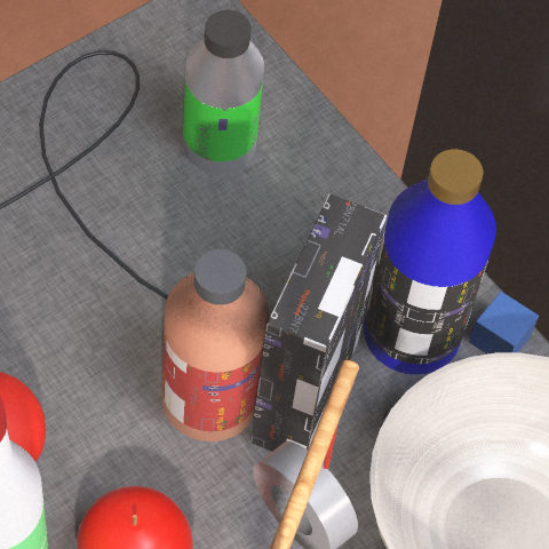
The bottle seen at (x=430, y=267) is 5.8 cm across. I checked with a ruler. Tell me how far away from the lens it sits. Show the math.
Real size = 5.8 cm (your figure)
Endpoints: (380, 245), (482, 277)
Size in the image = √((482 - 380)² + (277 - 245)²) = 107 px
Focal length ≈ 1830 px
Depth = focal length · real size / size in the image = 1830 · 5.8 / 107 = 99.2 cm
